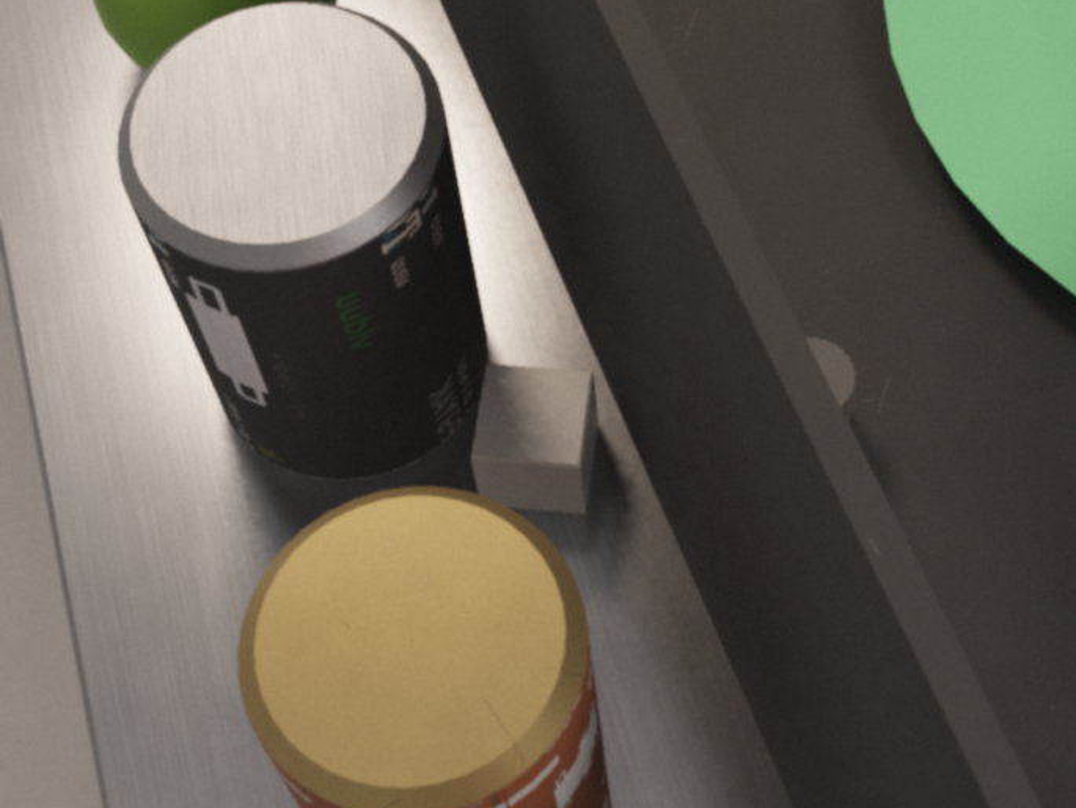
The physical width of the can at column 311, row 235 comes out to 7 cm.
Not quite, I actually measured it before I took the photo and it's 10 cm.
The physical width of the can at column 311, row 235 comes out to 10 cm.
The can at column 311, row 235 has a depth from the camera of 58 cm.
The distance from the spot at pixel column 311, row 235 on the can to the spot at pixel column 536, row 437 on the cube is 13 cm.
